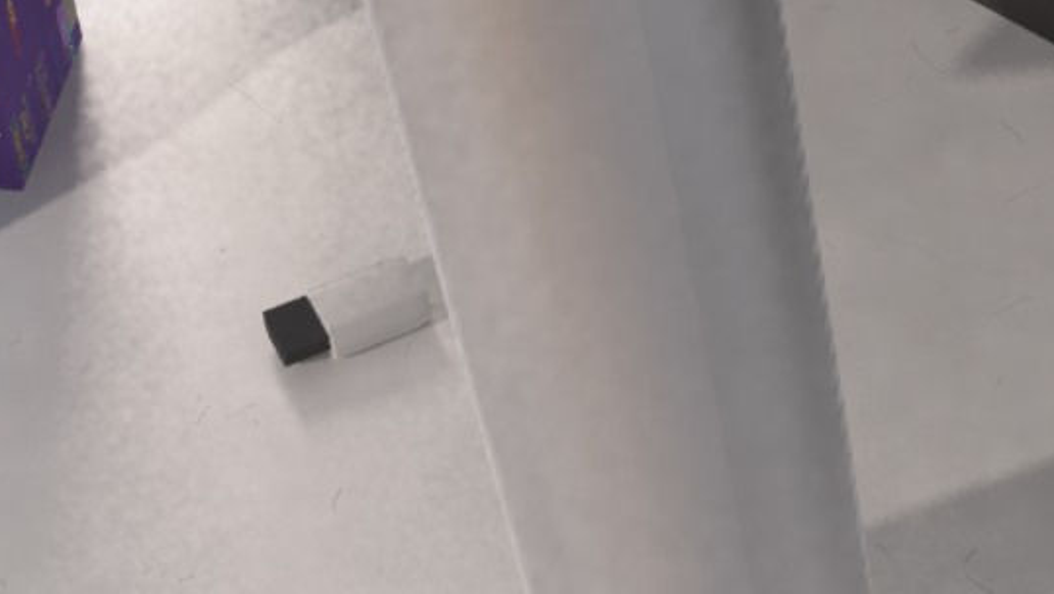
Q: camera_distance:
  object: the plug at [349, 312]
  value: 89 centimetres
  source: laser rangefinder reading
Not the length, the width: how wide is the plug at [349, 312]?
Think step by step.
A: Depth ≈ 89.0 cm (given)
Edges: (333, 279), (362, 350)
Span in the image = √((362 - 333)² + (350 - 279)²) = 77 px
Focal length ≈ 2420 px
Real span = depth × span in the image / focal length = 89.0 × 77 / 2420 = 2.8 cm
